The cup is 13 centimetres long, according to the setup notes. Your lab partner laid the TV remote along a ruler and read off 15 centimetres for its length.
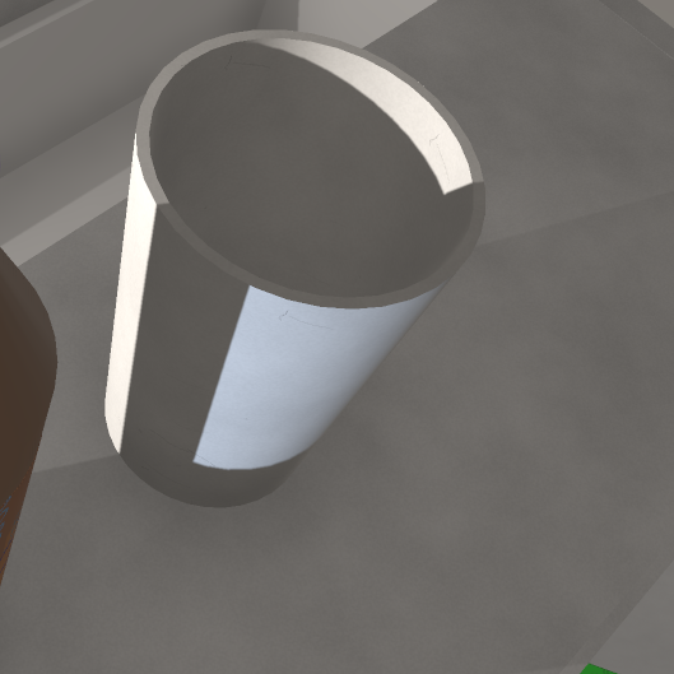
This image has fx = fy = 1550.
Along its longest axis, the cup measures 13 centimetres.
